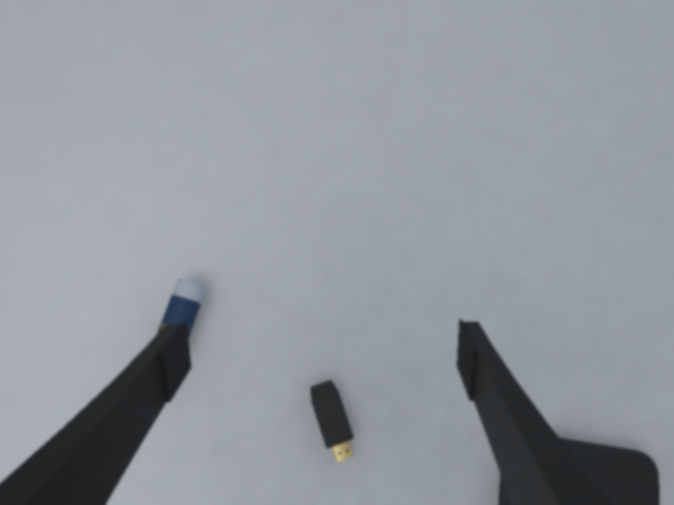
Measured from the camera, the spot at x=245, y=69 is 0.285 metres away.
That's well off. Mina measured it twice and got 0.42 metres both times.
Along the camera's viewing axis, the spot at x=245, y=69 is 0.42 metres out.
